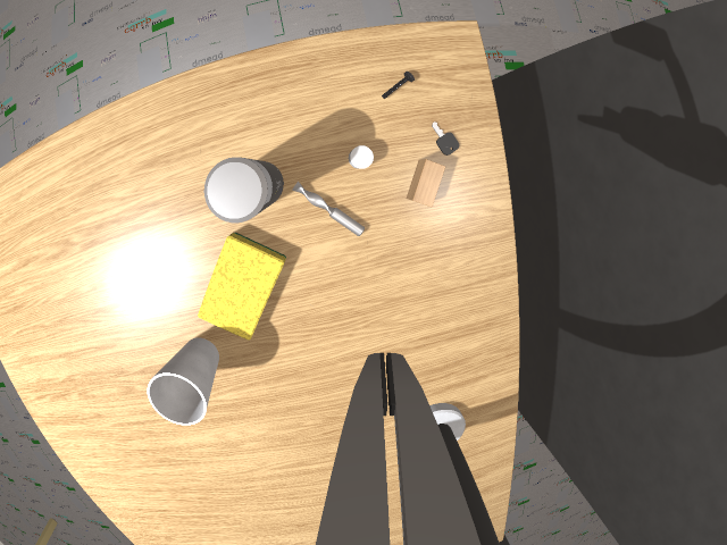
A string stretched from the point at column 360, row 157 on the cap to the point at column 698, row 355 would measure 59.6 cm.
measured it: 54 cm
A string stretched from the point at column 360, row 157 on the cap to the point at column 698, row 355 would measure 54 cm.
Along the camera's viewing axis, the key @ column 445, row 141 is 35.6 cm out.
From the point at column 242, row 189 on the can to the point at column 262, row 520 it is 56.8 cm.
